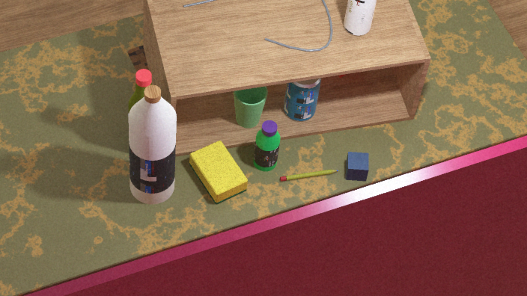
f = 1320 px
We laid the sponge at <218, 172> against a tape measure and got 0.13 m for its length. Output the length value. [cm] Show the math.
Real size ~ 13.0 cm (as stated)
No estimate is needed, so the answer is 13.0 cm.
